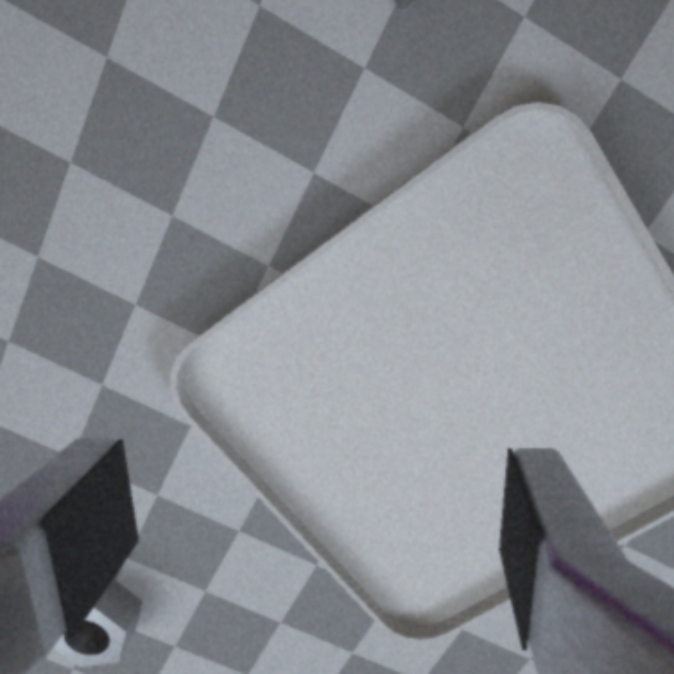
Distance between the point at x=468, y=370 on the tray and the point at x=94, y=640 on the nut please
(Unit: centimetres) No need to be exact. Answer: It comes to 22 centimetres.
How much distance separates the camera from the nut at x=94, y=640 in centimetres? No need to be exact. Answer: Roughly 27 centimetres from the viewpoint.
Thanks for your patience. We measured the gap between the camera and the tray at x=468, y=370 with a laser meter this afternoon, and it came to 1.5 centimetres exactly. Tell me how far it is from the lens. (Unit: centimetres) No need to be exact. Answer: About 21 centimetres, going by the photo. Is 1.5 centimetres a typo?
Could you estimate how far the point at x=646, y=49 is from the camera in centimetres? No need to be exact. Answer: Roughly 17 centimetres from the viewpoint.
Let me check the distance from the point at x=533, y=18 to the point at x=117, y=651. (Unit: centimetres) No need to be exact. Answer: ~31 centimetres
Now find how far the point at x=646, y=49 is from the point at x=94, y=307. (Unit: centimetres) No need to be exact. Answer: I get 22 centimetres.
